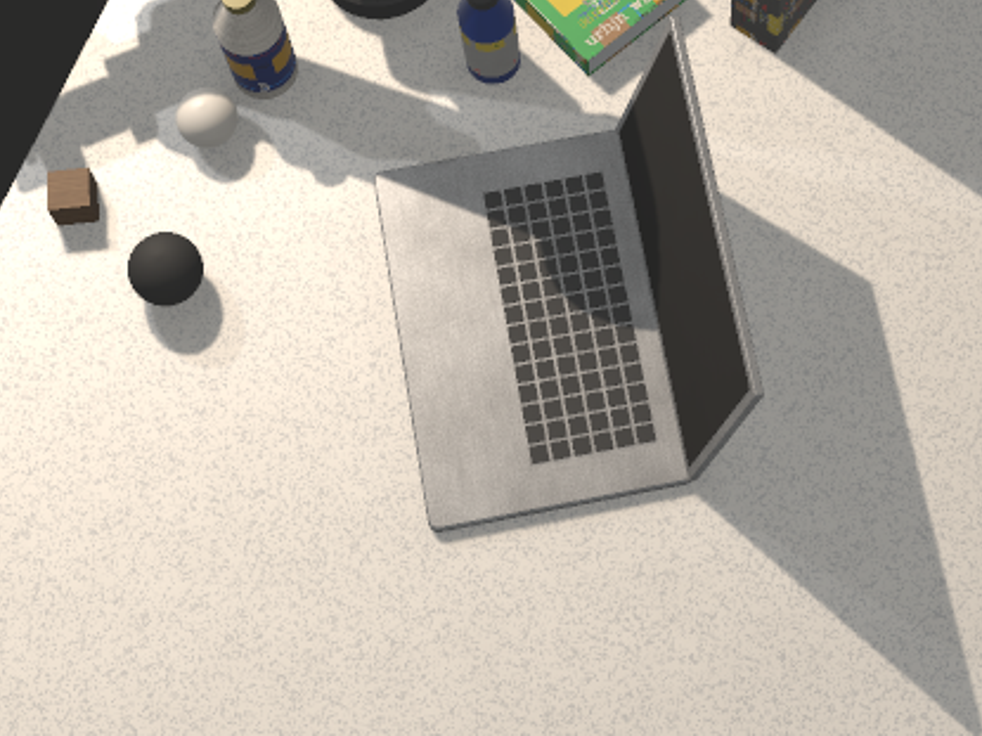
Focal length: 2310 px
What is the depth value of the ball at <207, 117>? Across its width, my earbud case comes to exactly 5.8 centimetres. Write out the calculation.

Actual span: about 5.6 cm
Endpoints: (185, 95), (229, 139)
Span in pixels = sqrt((229 - 185)^2 + (139 - 95)^2) = 62 px
Distance from the camera = focal length * actual span / span in pixels = 2310 * 5.6 / 62 = 208.6 cm
